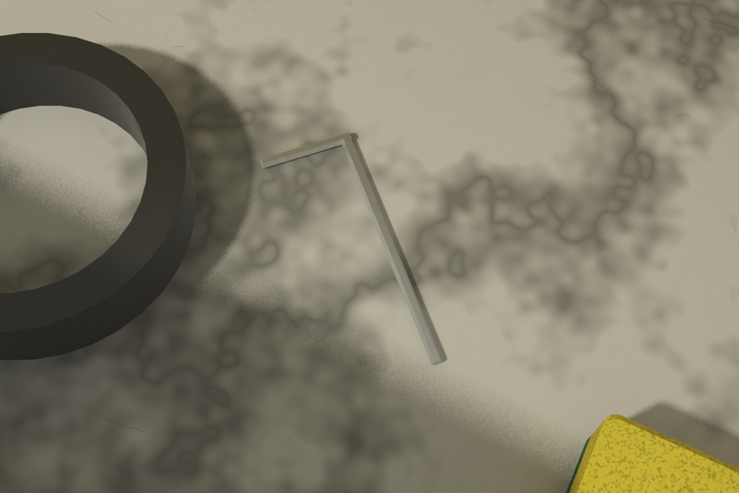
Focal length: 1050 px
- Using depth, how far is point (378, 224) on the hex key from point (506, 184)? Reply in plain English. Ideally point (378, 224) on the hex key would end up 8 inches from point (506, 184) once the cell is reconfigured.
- It comes to 1.8 inches.
